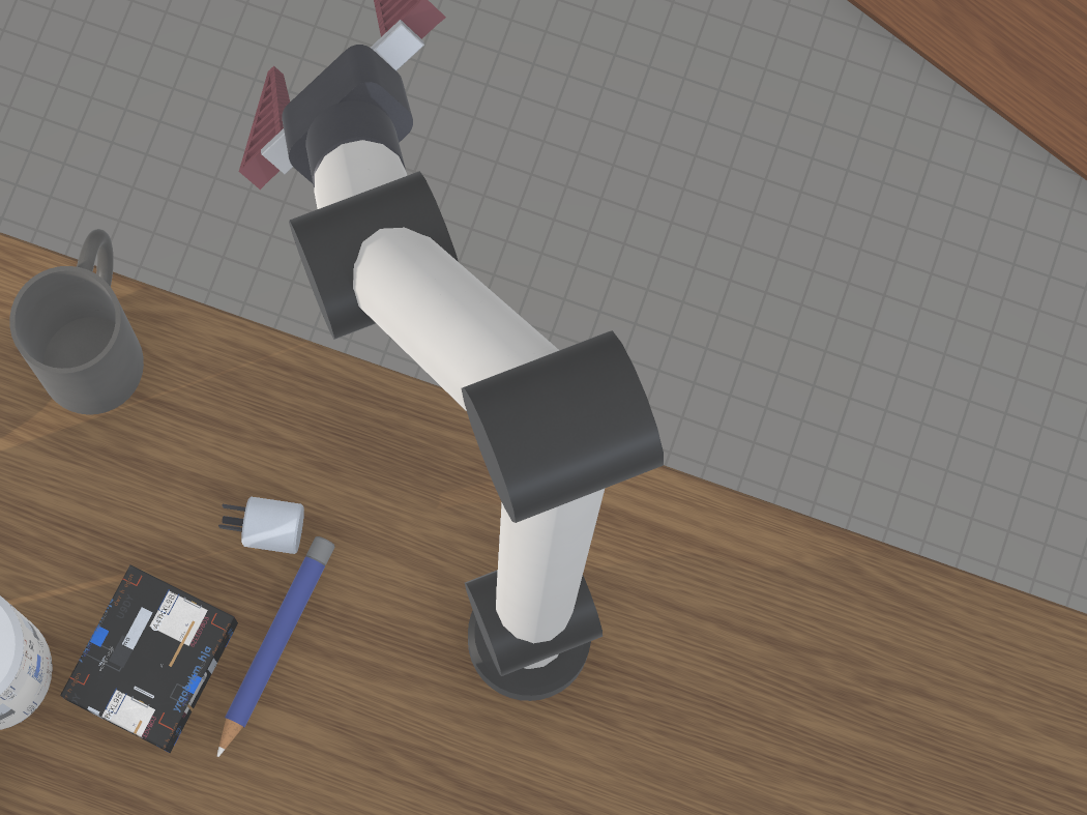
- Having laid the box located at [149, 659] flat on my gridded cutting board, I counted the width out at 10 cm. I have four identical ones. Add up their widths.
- That comes to 40 cm.
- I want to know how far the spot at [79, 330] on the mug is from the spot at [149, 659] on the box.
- I get 29 cm.
